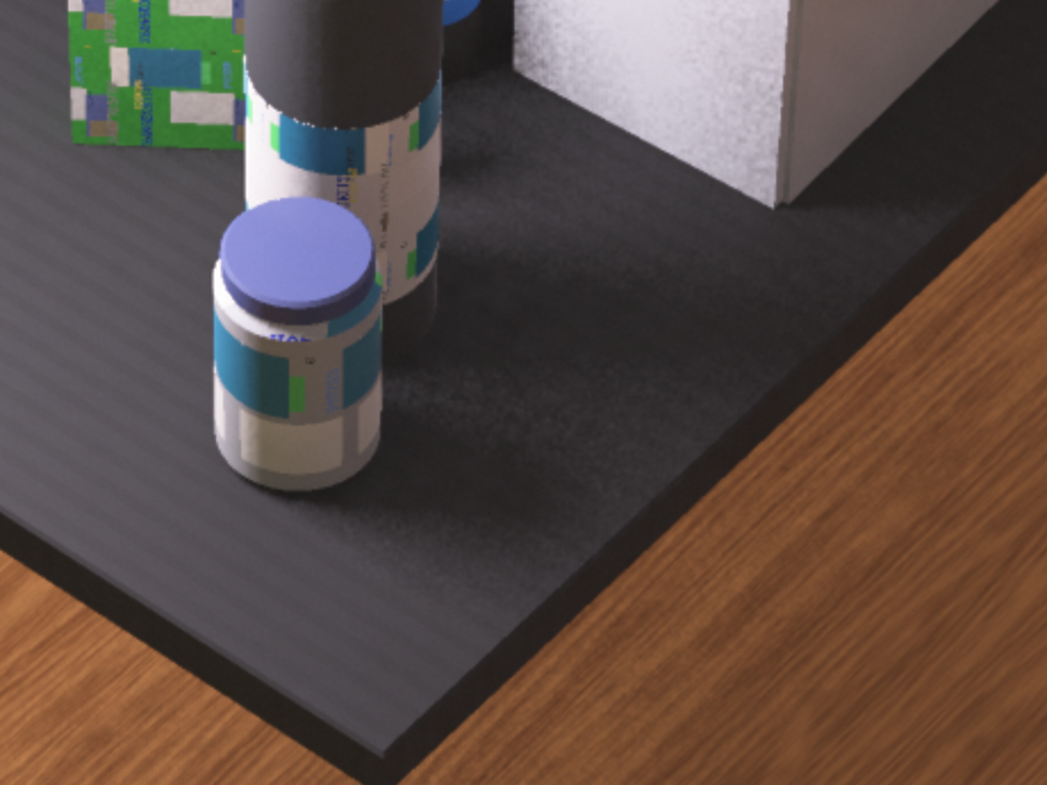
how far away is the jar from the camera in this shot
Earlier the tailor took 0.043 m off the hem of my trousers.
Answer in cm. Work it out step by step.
Real size ≈ 13.5 cm
Edges: (298, 196), (298, 490)
Size in the image = 490 − 196 = 294 px
Focal length ≈ 6240 px
Depth = focal length × real size ÷ size in the image = 6240 × 13.5 ÷ 294 = 286.5 cm
